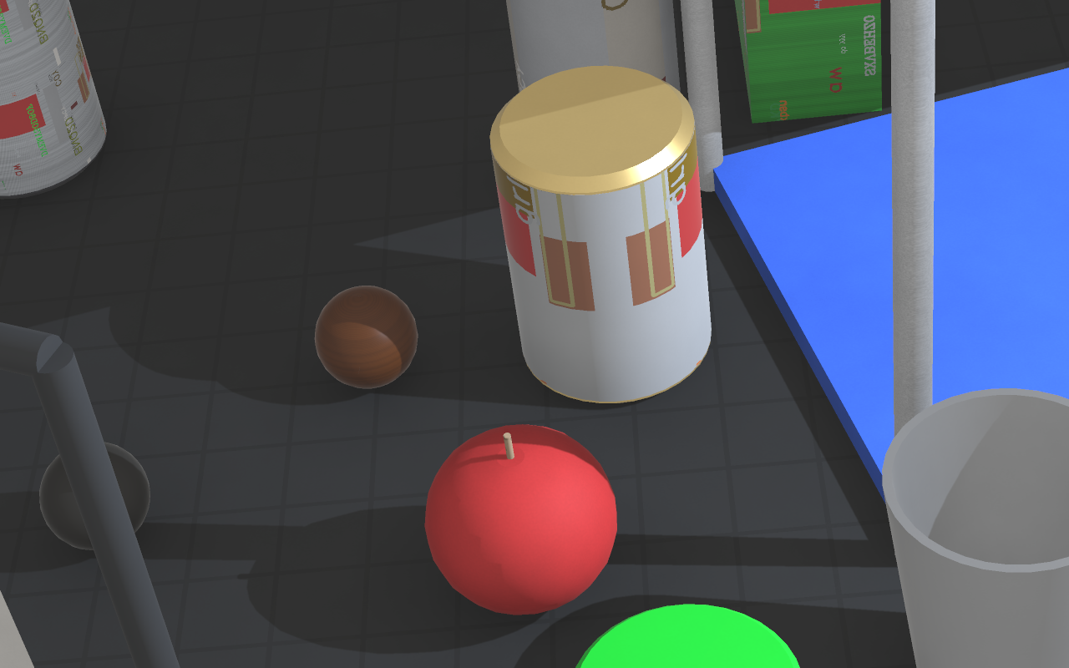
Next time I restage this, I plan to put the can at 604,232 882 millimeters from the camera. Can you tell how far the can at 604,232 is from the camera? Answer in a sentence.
The range from the camera to the can at 604,232 is 799 millimeters.
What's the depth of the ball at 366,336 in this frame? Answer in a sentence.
Relative to the camera, the ball at 366,336 sits at a depth of 854 millimeters.
